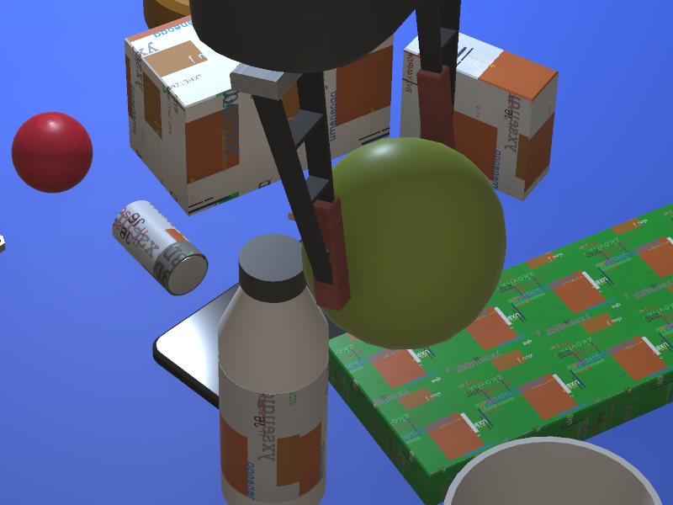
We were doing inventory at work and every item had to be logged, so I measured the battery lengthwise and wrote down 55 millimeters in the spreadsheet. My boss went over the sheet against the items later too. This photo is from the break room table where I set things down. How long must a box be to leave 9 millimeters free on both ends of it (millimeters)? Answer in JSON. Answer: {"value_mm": 73}
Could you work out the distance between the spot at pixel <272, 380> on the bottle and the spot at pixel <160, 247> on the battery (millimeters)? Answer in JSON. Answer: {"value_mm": 185}
